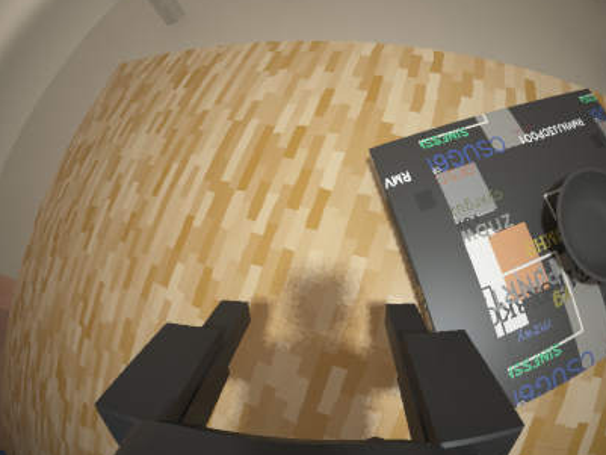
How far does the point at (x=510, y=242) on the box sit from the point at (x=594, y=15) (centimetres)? 200.6 centimetres
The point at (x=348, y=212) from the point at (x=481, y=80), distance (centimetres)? 20.2 centimetres
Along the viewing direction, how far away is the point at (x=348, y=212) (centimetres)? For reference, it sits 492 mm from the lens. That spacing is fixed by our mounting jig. 49.2 centimetres
